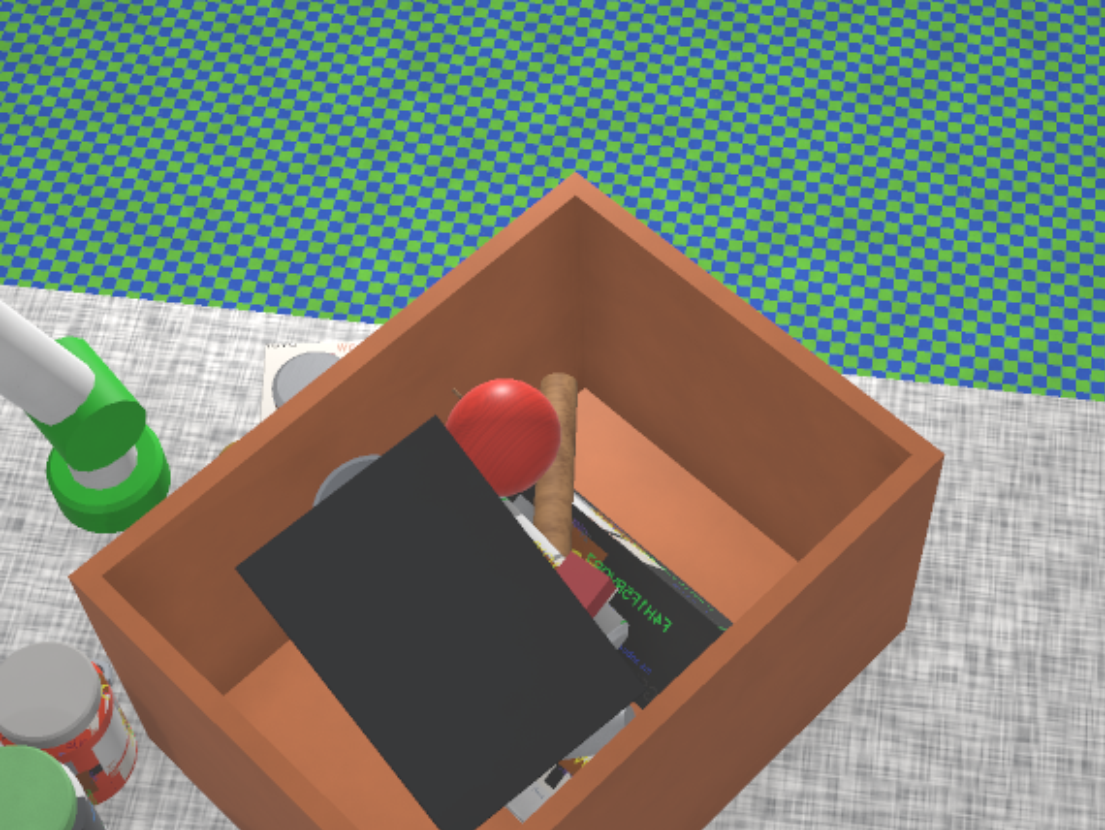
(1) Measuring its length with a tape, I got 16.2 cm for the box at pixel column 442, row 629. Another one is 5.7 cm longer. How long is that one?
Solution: Going by the figure you gave, it's 21.9 cm.
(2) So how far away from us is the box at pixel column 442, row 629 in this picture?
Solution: 96.5 cm.
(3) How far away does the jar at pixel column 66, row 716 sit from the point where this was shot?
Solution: 110.3 cm.
